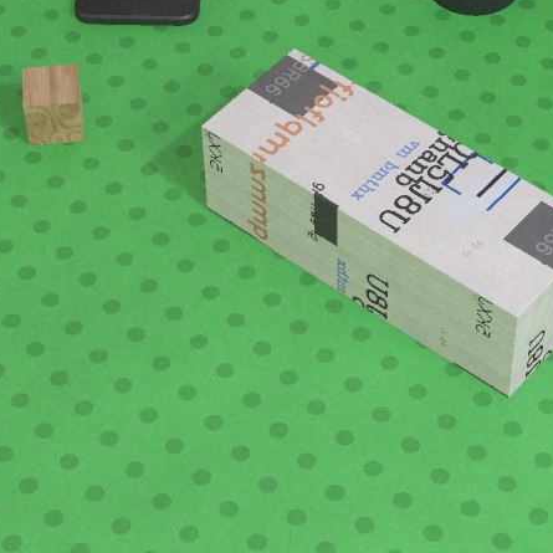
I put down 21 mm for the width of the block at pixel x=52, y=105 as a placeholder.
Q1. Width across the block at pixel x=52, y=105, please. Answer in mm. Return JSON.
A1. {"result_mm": 33}

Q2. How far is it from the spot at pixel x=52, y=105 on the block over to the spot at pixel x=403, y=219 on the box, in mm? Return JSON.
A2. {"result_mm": 234}

